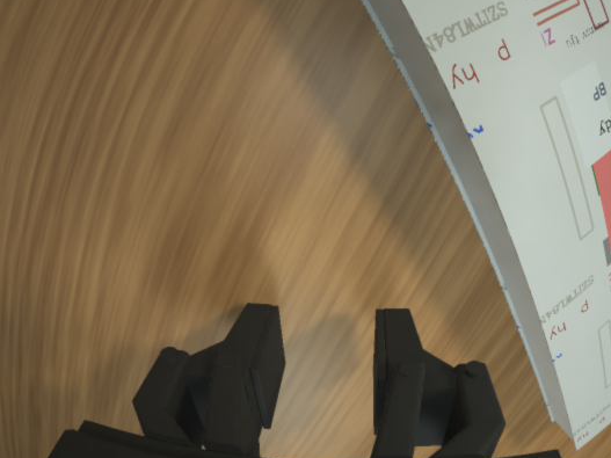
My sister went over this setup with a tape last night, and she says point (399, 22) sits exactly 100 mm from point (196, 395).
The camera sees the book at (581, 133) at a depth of 83 mm.
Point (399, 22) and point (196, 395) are 100 mm apart.
